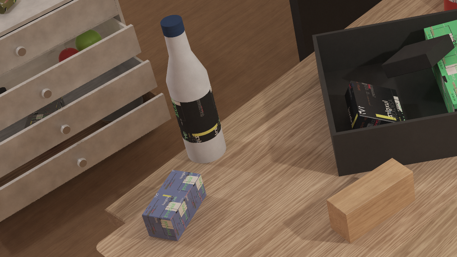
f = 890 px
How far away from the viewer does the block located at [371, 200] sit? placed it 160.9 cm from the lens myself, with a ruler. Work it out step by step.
Distance ≈ 160.9 cm (from the question)
So the depth is 160.9 cm.
